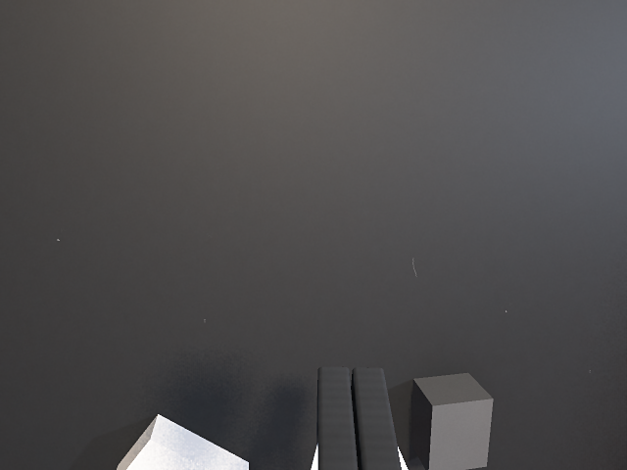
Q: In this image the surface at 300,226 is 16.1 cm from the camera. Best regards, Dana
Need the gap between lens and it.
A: 16.1 cm
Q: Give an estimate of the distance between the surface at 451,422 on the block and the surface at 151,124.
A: 16.4 cm
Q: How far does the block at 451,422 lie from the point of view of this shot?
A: 17 cm
